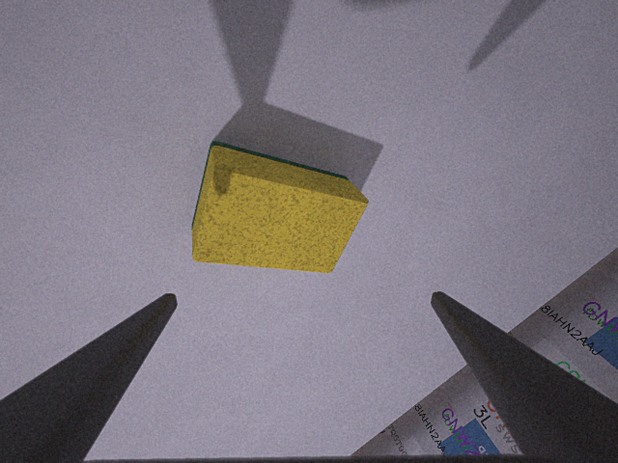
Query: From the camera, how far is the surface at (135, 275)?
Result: 18.5 cm.
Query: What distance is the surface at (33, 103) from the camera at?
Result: 12.3 cm.
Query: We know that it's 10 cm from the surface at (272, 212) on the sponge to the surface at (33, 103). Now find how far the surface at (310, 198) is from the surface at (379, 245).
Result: 9.9 cm.
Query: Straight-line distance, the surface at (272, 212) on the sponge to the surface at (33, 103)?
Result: 10 cm.
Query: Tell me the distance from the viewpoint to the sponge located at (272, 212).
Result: 13.9 cm.
